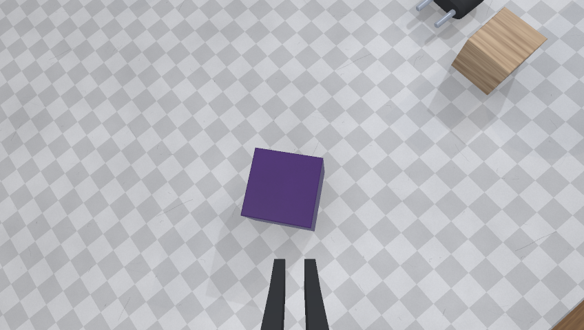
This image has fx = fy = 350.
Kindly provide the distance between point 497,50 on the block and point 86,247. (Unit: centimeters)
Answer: 31 cm.
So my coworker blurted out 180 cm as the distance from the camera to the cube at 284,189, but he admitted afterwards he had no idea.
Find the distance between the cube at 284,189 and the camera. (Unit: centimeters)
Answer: 20 cm.
